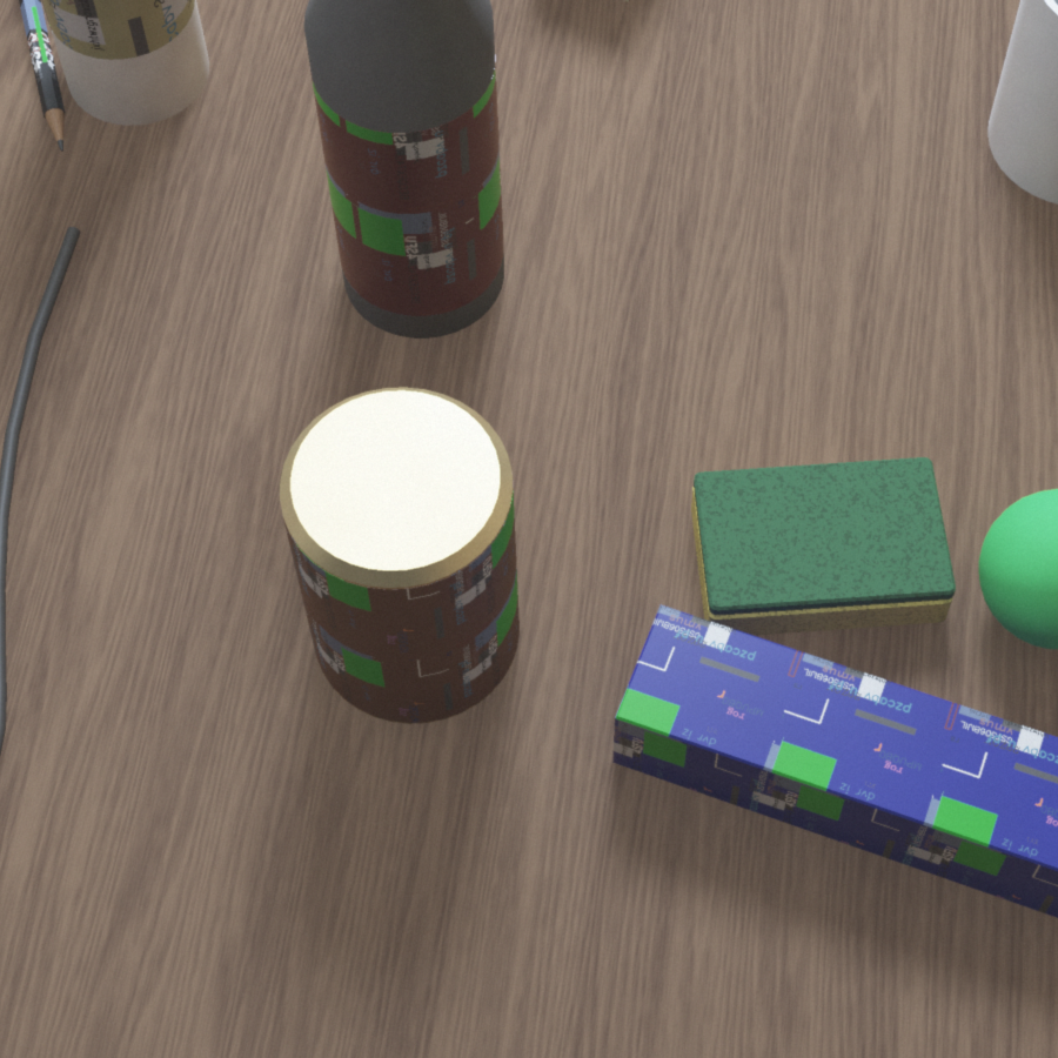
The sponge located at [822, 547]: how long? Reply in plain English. 89 mm or so.
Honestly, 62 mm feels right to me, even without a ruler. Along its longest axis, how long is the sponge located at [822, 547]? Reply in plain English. close to 89 mm
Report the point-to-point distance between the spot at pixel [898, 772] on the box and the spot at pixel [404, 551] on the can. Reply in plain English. 180 mm
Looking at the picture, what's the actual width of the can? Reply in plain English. Roughly 71 mm.
